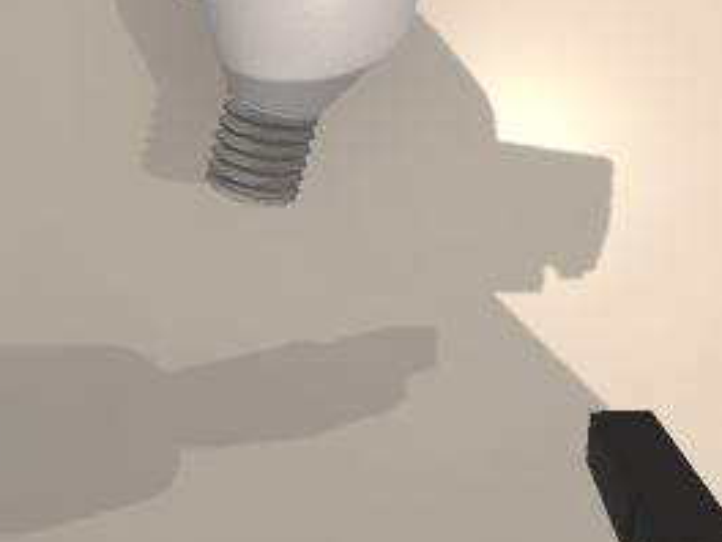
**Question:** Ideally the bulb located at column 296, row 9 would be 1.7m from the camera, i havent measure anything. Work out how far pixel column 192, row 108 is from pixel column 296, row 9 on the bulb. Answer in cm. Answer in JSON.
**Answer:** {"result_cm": 4.9}

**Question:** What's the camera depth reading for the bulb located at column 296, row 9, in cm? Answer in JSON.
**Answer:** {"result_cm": 11.6}

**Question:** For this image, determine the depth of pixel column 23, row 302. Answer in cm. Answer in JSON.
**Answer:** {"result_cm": 17.5}

